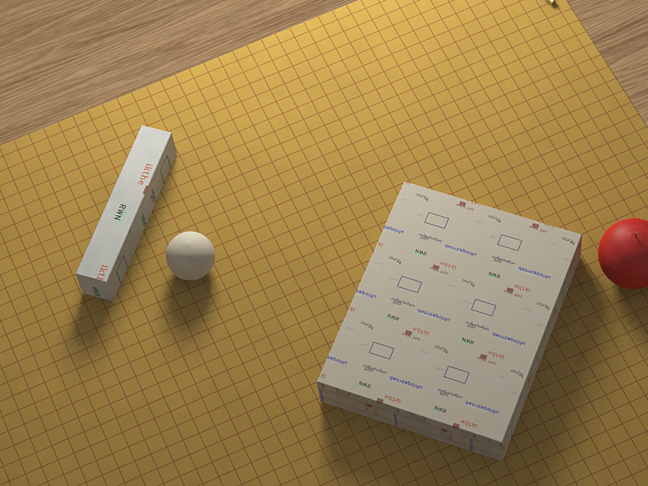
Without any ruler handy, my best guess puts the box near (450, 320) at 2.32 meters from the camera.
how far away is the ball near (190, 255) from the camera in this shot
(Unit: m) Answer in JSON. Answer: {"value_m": 2.21}
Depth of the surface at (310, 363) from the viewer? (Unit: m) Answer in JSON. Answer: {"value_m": 2.19}
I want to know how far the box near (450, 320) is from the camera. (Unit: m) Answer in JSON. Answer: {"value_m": 2.15}
